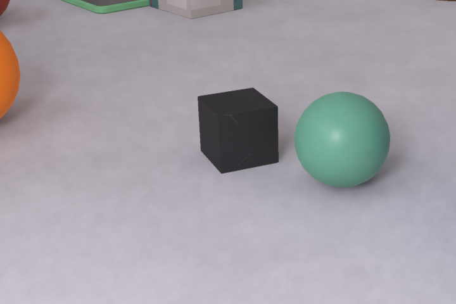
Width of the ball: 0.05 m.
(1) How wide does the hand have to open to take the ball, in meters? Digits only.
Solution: 0.05
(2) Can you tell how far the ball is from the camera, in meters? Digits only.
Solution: 0.38
